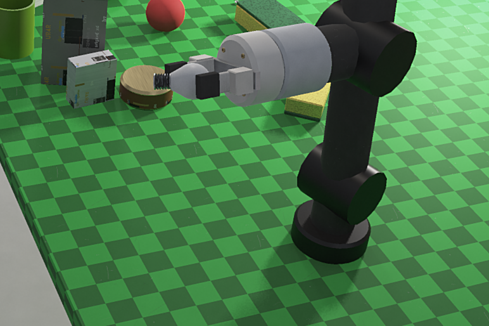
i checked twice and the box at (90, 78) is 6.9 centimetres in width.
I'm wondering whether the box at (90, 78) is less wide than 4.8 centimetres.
no

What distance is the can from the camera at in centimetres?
147.9 centimetres

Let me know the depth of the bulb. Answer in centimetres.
92.3 centimetres

